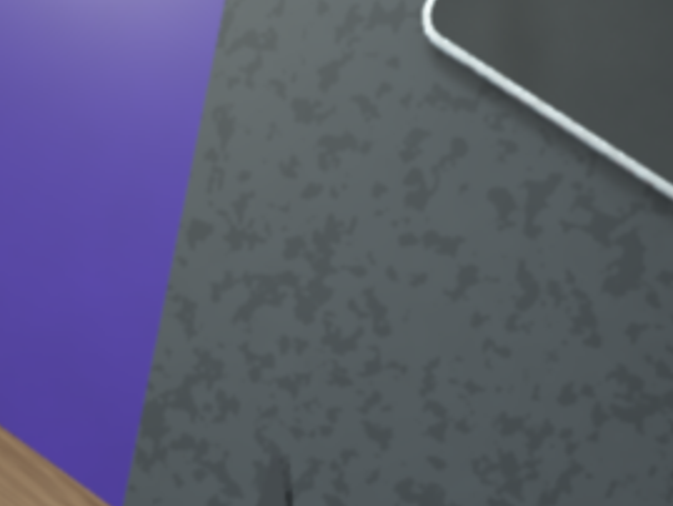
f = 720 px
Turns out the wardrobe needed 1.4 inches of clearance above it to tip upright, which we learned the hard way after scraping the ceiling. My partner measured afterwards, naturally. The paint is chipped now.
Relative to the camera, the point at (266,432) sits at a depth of 11 inches.
